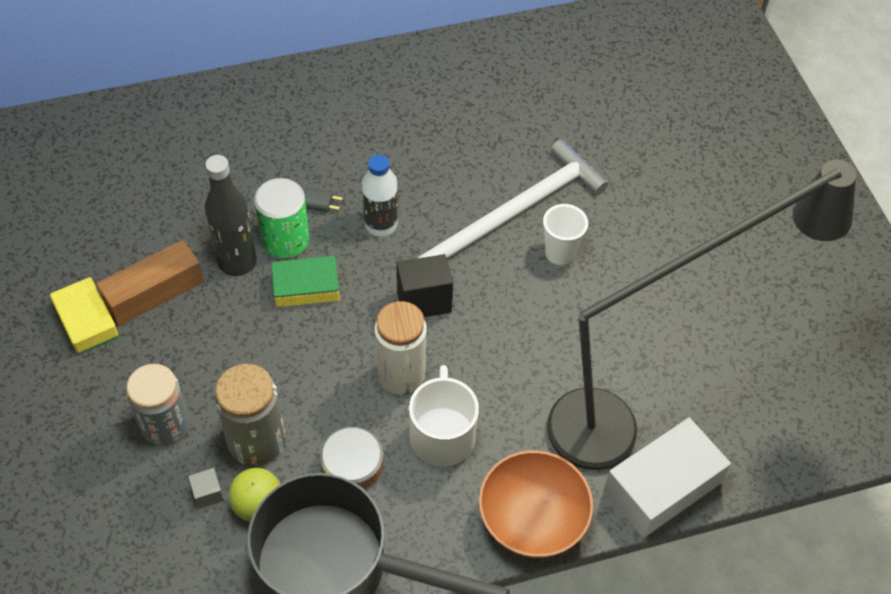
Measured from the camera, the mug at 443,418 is 6ft away.
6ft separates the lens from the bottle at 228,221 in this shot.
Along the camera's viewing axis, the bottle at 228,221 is 6ft out.
